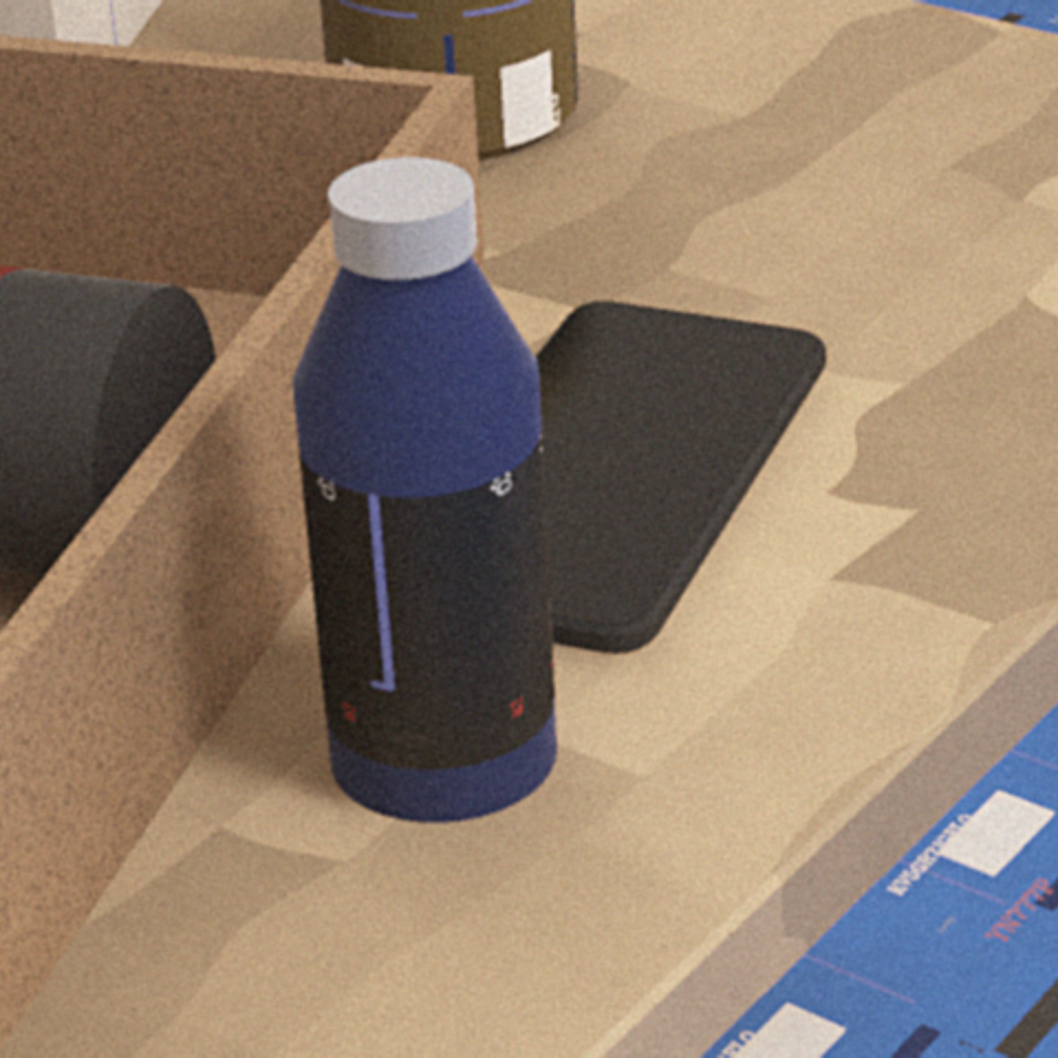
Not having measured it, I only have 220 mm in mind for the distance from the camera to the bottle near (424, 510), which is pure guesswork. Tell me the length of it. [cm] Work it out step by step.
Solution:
Distance ≈ 67.1 cm
Endpoints: (403, 158), (441, 823)
Size in the image = √((441 - 403)² + (823 - 158)²) = 666 px
Focal length ≈ 3090 px
Actual size = distance × size in the image / focal length = 67.1 × 666 / 3090 = 14.5 cm
